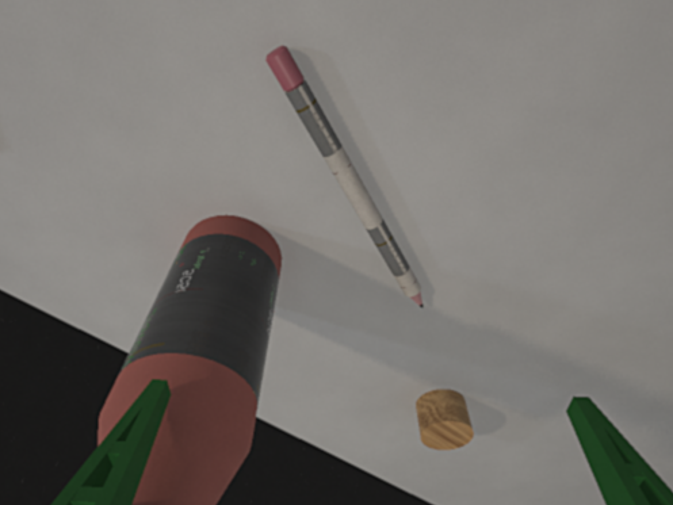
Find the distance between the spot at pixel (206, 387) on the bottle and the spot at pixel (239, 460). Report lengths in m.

0.026 m

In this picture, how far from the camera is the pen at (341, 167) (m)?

0.177 m

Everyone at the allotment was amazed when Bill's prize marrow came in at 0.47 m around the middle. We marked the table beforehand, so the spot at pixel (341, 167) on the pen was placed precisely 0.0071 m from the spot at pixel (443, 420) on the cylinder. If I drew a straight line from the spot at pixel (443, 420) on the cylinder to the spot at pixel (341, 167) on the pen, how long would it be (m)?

About 0.162 m, going by the photo. Is 0.0071 m a typo?

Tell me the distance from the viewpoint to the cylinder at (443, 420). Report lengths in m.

0.255 m

